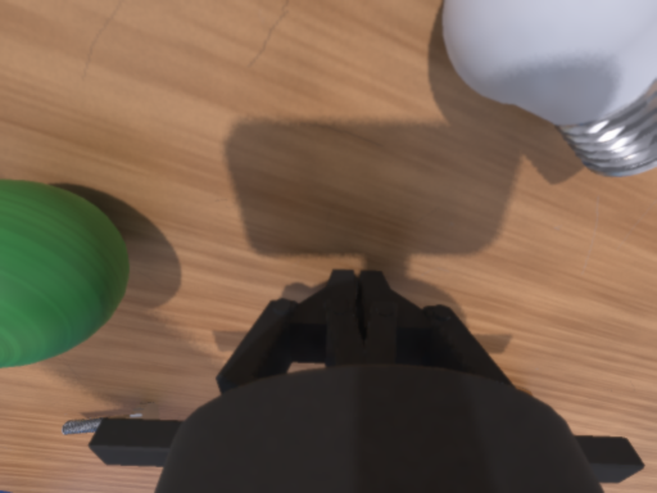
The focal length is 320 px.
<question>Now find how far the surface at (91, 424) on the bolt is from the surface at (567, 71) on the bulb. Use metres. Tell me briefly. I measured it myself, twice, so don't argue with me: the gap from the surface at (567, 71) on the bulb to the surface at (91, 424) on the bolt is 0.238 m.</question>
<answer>0.238 m</answer>
